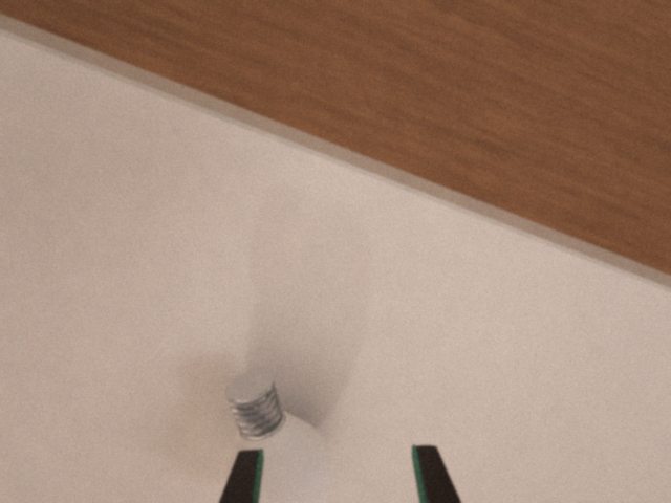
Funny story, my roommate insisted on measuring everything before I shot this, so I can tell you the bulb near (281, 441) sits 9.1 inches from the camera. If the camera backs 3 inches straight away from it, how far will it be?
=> 12.1 inches.
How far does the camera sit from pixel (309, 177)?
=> 8.6 inches.
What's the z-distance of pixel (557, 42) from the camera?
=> 26.9 inches.
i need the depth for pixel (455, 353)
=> 9.9 inches.
